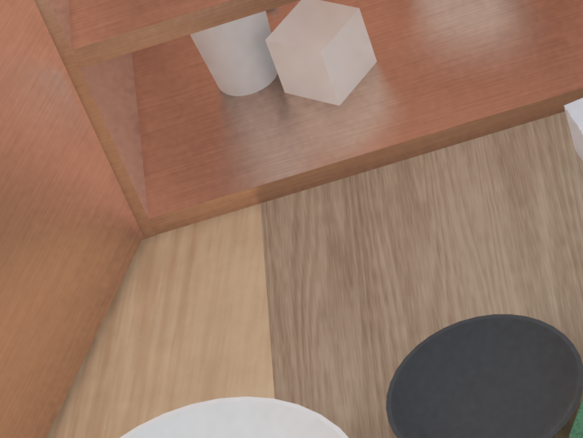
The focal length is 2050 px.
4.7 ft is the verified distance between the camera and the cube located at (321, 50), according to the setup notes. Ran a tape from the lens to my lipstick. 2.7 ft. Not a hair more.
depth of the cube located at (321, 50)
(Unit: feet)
4.7

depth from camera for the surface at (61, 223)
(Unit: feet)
4.4

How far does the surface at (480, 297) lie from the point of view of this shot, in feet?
4.3

